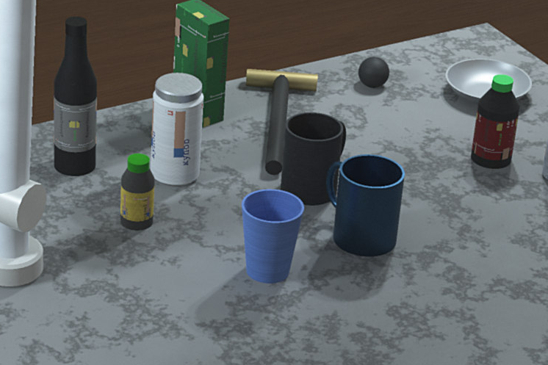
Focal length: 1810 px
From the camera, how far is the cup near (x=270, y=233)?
7.6 ft.

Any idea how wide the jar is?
0.2 ft.

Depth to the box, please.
8.7 ft.

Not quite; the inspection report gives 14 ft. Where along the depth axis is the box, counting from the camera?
14 ft.

